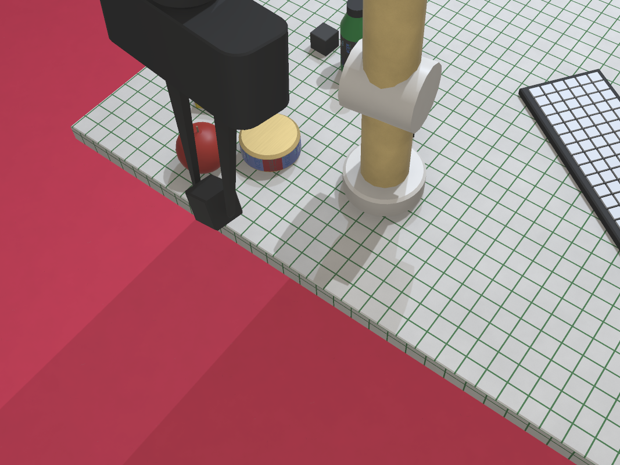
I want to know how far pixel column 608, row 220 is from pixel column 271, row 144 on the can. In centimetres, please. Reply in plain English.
Estimated: 45.2 cm.

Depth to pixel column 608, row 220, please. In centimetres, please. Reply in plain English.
Estimated at 93.1 cm.

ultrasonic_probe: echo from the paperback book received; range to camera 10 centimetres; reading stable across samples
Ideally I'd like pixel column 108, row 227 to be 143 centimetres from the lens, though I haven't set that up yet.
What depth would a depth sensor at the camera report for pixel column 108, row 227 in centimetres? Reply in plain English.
Pixel column 108, row 227 sits about 206.5 cm away.

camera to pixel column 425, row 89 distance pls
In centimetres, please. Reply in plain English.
Estimated at 80.9 cm.

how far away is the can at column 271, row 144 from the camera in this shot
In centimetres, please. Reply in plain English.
That's 99.8 cm.

